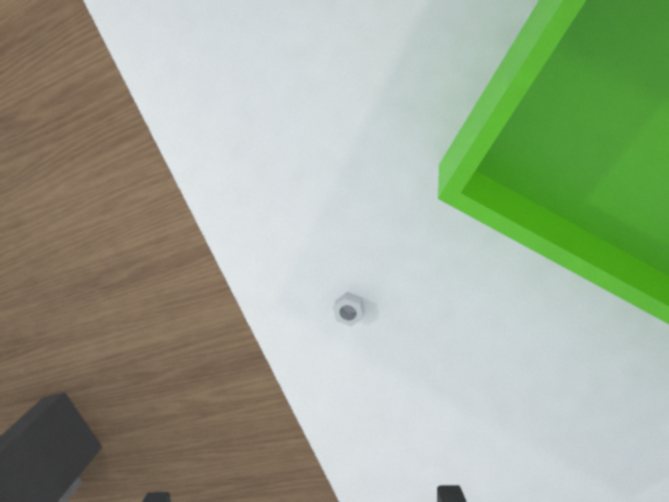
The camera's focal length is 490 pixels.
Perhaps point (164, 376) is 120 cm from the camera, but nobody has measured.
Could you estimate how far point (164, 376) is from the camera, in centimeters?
138.8
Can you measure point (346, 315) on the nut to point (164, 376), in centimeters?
119.7
